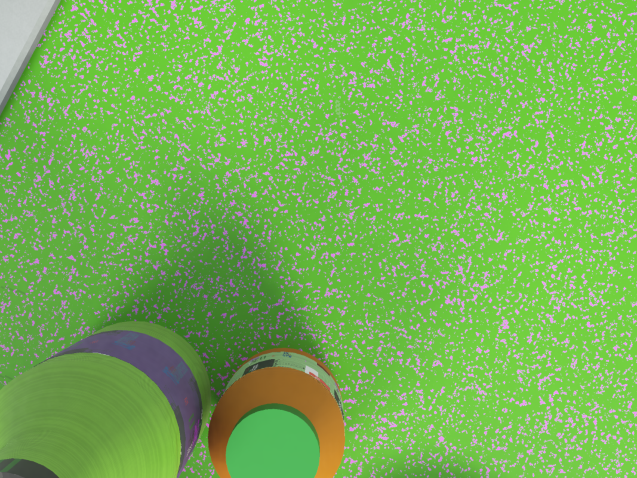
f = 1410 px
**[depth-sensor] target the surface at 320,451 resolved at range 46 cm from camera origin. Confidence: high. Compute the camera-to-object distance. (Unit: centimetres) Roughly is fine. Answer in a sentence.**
Along the camera's viewing axis, the surface at 320,451 is 46 cm out.

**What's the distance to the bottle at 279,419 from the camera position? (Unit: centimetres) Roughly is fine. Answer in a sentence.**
The range from the camera to the bottle at 279,419 is 44 cm.

